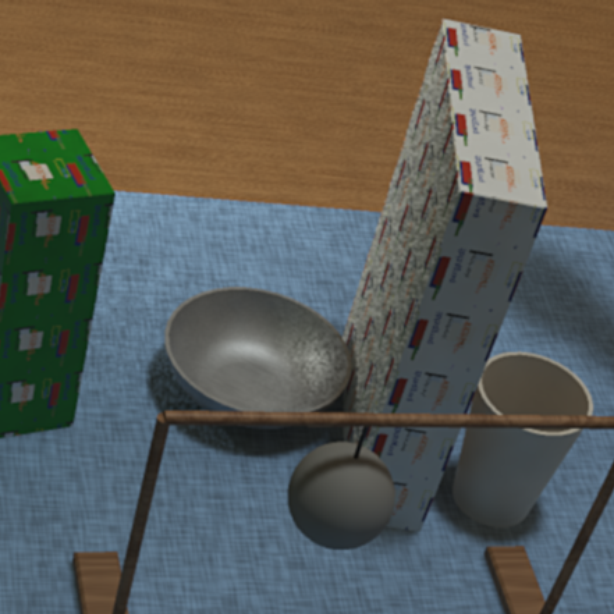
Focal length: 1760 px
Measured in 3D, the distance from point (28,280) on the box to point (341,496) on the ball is 0.274 m.
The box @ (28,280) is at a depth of 1.165 m.
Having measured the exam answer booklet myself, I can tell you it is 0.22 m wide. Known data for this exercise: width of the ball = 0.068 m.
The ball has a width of 0.068 m.
